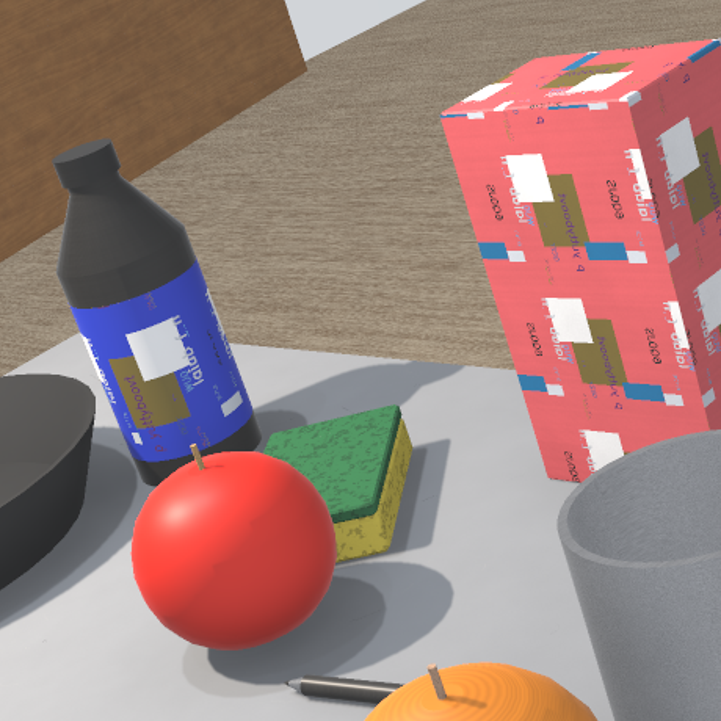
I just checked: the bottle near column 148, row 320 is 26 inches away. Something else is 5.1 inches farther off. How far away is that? 31.1 inches
